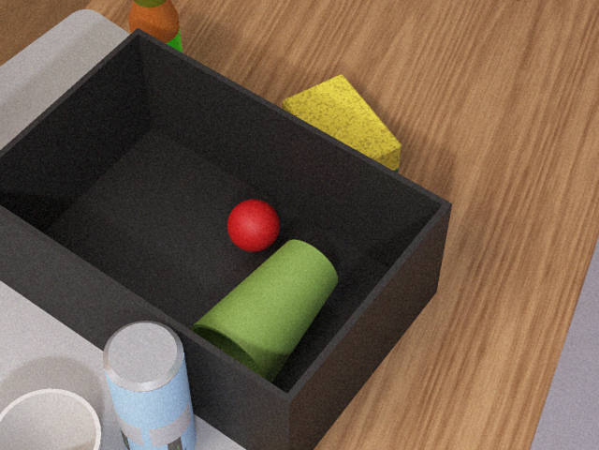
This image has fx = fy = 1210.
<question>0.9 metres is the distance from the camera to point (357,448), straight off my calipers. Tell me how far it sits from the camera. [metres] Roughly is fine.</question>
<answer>0.9 metres</answer>
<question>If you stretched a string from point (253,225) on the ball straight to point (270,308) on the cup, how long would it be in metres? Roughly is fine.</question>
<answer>0.1 metres</answer>
